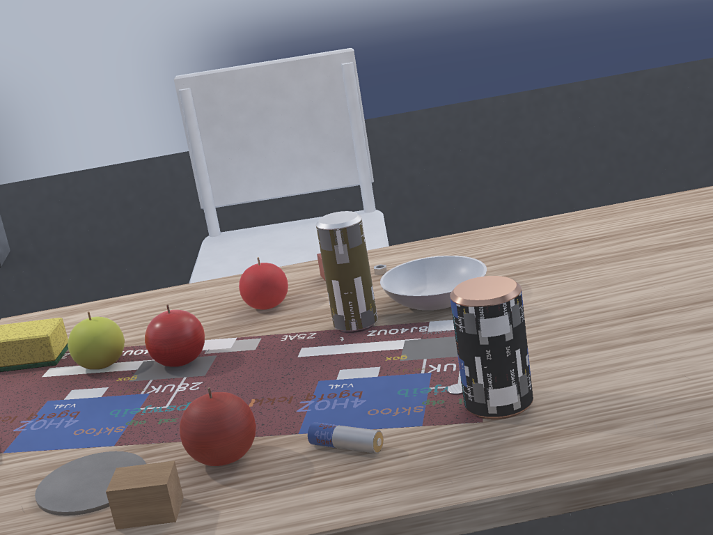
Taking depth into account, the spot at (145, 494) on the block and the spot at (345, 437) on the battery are 18.8 centimetres apart.
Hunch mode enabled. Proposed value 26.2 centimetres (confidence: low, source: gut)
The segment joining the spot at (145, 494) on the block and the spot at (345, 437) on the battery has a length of 18.8 centimetres.
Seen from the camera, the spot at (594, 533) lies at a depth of 204.2 centimetres.
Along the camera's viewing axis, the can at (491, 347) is 98.4 centimetres out.
